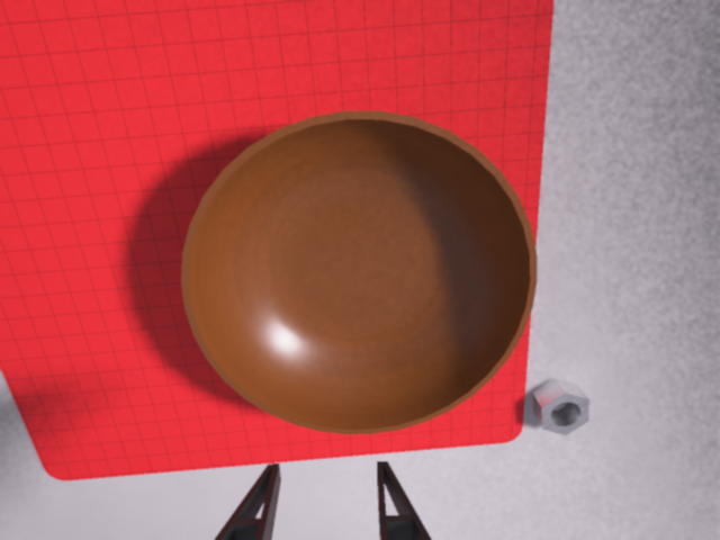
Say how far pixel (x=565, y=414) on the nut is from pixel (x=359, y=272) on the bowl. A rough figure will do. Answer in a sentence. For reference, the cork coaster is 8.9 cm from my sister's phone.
The segment joining pixel (x=565, y=414) on the nut and pixel (x=359, y=272) on the bowl has a length of 15 cm.
